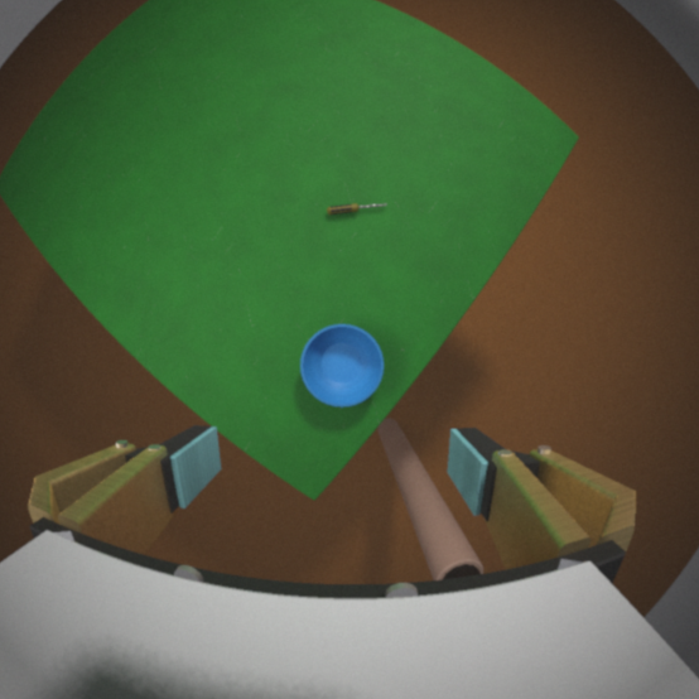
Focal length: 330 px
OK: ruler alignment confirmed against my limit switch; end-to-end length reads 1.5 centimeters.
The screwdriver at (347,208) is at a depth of 42.1 centimeters.
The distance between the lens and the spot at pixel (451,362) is 136.8 centimeters.
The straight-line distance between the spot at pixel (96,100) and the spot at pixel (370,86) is 55.5 centimeters.
